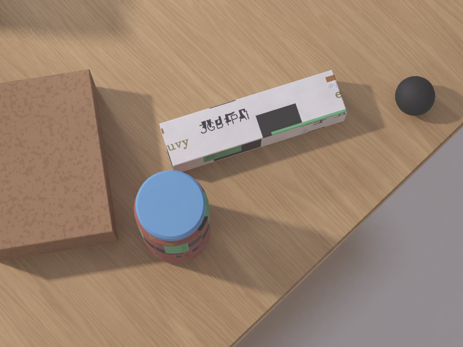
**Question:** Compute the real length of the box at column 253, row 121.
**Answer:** Around 179 millimetres

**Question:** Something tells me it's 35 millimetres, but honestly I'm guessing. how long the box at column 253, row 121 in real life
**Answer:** Around 179 millimetres

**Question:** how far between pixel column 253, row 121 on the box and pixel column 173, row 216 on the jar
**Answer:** Around 169 millimetres

